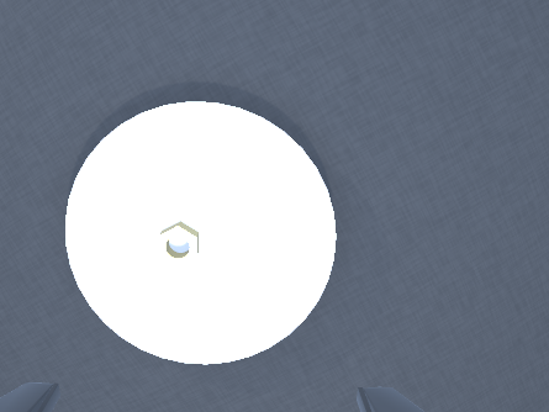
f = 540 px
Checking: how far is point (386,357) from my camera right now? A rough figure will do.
16 inches.
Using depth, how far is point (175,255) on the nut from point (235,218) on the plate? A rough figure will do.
2 inches.
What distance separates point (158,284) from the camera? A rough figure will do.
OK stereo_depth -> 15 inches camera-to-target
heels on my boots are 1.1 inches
15 inches.
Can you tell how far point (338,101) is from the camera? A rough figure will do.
14 inches.
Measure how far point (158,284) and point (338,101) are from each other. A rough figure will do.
7 inches.
